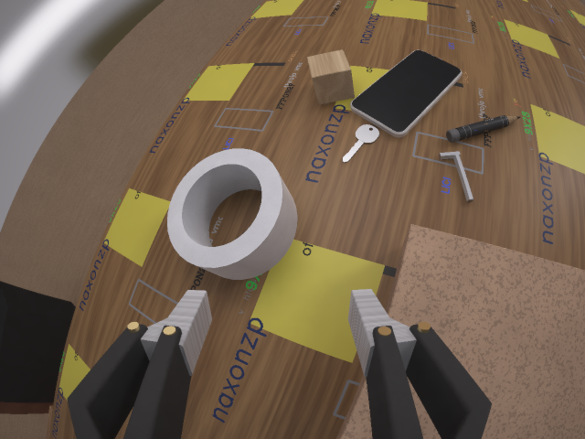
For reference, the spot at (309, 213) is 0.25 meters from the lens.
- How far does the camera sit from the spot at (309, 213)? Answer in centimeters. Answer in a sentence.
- That's 25 cm.
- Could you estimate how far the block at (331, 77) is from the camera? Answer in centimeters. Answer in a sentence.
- The depth is 26.2 cm.
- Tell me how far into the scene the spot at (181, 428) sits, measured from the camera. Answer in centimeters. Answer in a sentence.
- It's 6.4 cm away.
